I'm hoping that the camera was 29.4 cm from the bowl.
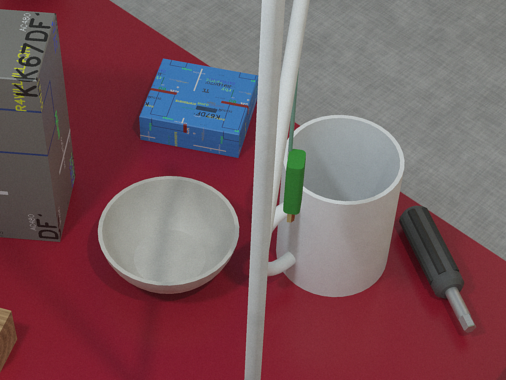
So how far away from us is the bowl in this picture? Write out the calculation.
Real size ≈ 9.9 cm
Edges: (98, 234), (238, 234)
Size in the image = 238 − 98 = 140 px
Focal length ≈ 1200 px
Depth = focal length × real size ÷ size in the image = 1200 × 9.9 ÷ 140 = 84.9 cm
